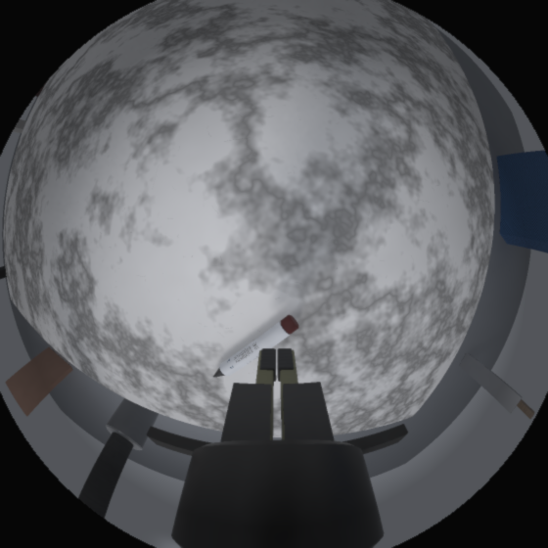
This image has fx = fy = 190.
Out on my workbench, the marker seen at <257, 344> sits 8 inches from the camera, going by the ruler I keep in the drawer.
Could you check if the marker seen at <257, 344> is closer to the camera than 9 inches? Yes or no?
Yes
